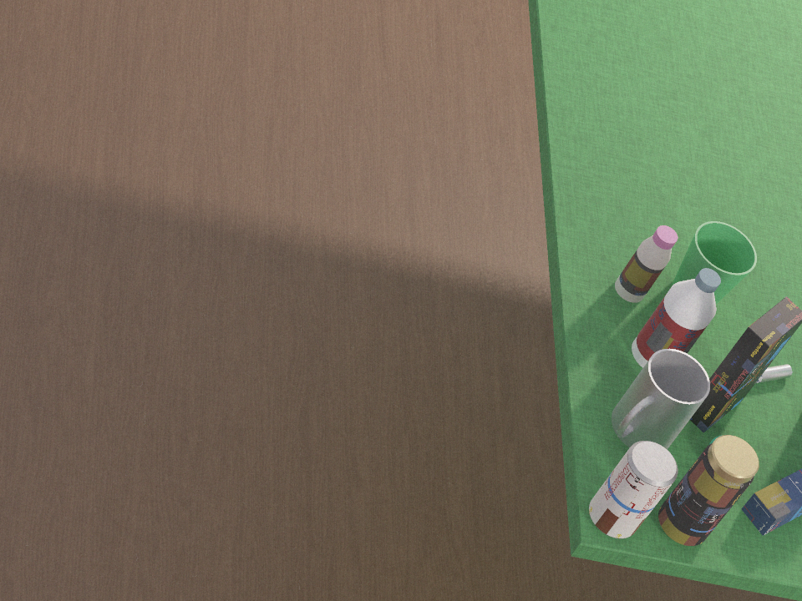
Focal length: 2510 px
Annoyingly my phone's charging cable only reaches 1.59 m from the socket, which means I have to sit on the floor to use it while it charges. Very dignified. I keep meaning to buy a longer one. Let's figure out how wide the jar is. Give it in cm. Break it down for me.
Distance ≈ 302.5 cm
Edges: (687, 472), (730, 507)
Apparent size = √((730 − 687)² + (507 − 472)²) = 55 px
Physical size = distance × apparent size / focal length = 302.5 × 55 / 2510 = 6.6 cm
